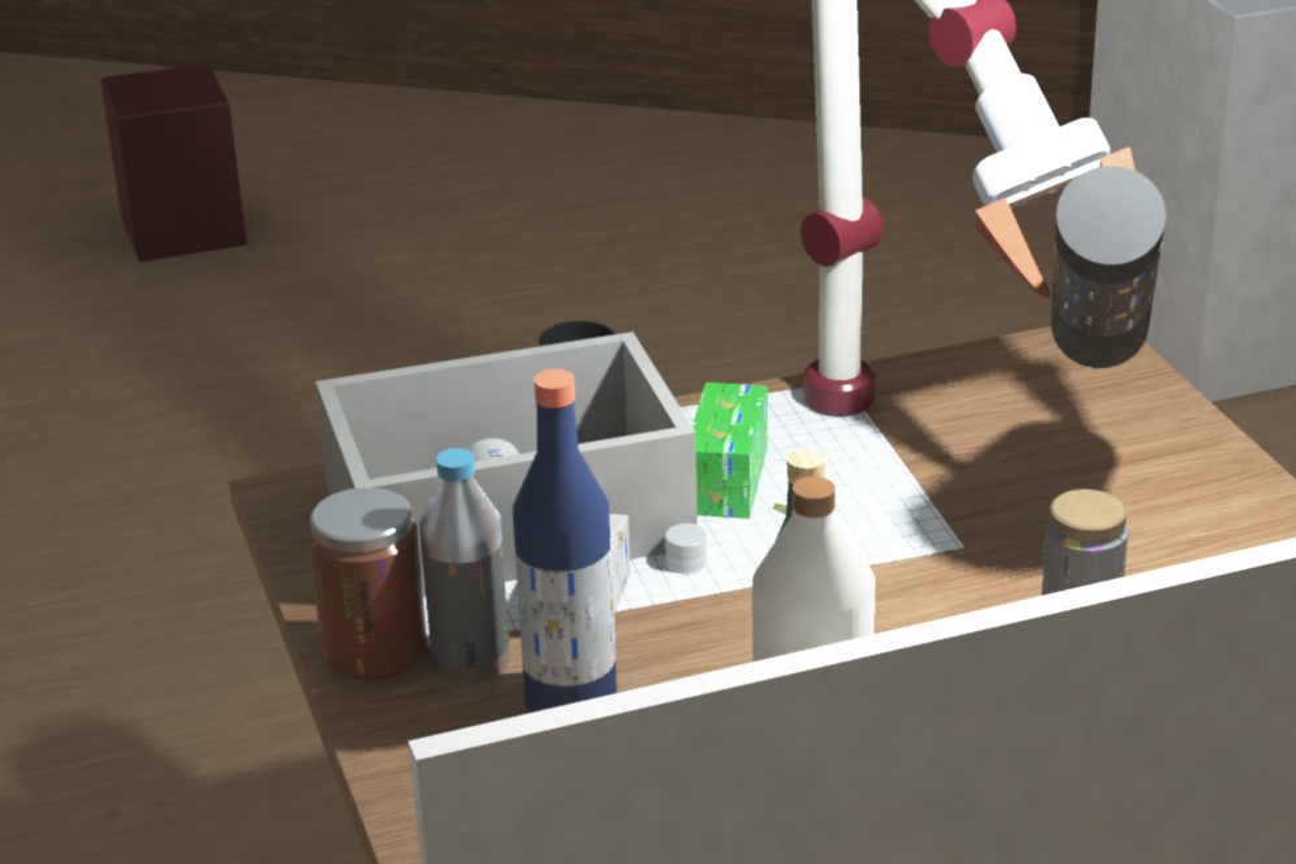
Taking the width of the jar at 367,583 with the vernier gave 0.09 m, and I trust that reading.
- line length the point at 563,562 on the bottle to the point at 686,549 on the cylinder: 0.28 m
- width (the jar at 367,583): 0.09 m
